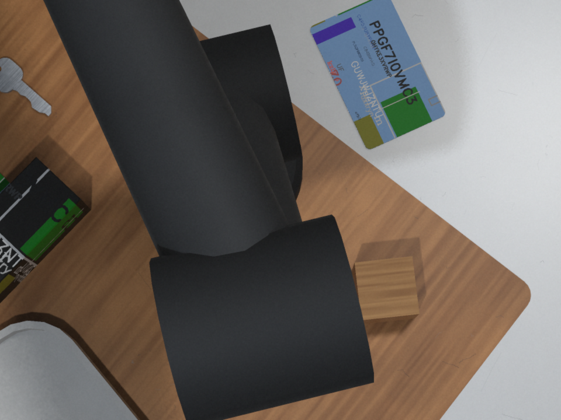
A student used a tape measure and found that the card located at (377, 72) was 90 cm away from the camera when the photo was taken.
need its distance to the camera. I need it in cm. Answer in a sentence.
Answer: The distance from the camera to the card located at (377, 72) is 90 centimetres.
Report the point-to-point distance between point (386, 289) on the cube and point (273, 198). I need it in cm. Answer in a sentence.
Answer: Taking depth into account, point (386, 289) on the cube and point (273, 198) are 27.3 centimetres apart.
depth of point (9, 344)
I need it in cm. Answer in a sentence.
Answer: Seen from the camera, point (9, 344) lies at a depth of 87.5 centimetres.
